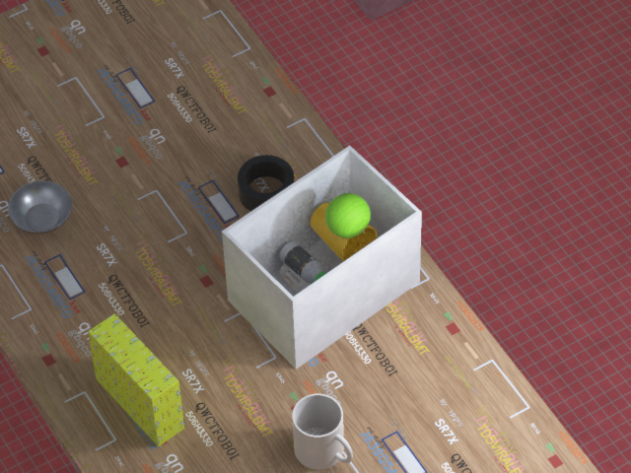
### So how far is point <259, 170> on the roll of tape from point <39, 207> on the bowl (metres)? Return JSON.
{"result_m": 0.43}

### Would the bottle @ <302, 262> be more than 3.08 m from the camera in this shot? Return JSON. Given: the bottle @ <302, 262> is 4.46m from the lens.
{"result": true}

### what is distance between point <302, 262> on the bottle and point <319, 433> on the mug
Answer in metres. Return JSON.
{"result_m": 0.33}

